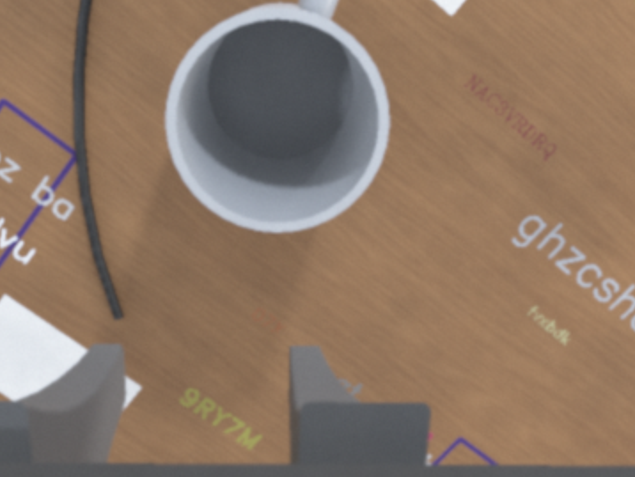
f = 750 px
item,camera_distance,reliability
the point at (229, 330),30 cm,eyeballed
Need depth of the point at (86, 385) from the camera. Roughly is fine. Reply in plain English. Depth: 10 cm.
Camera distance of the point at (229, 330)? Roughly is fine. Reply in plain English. It's about 35 cm away.
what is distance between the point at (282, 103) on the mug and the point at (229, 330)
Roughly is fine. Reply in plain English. 11 cm
